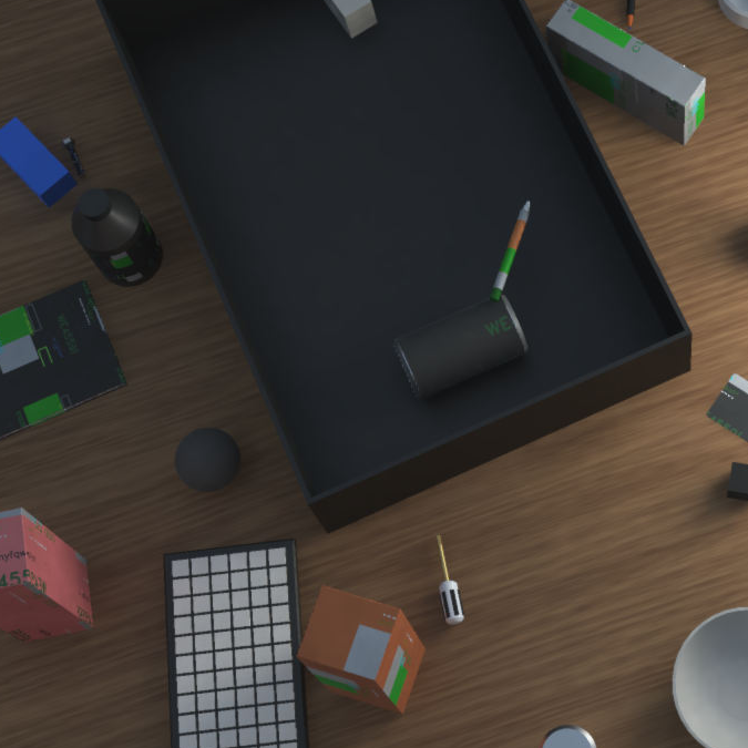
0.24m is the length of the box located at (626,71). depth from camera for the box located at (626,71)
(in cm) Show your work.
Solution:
Real size = 24.0 cm (your figure)
Opposite edges: (546, 25), (703, 117)
Apparent size = √((703 - 546)² + (117 - 25)²) = 182 px
Focal length ≈ 2050 px
Depth = focal length × real size / apparent size = 2050 × 24.0 / 182 = 270.3 cm
